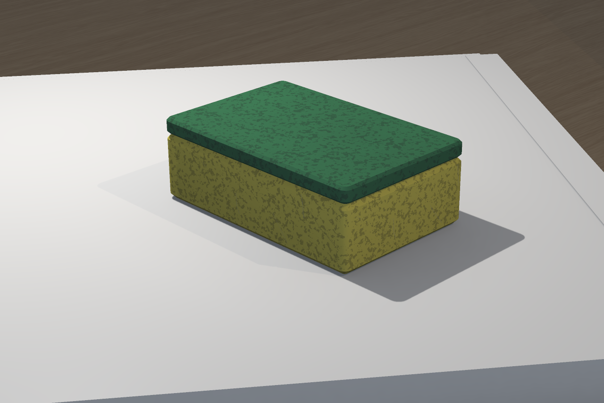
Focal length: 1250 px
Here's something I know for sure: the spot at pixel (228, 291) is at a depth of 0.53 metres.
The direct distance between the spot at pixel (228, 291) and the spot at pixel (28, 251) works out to 0.1 metres.
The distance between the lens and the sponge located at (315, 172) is 0.538 metres.
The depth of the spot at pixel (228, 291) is 0.53 metres.
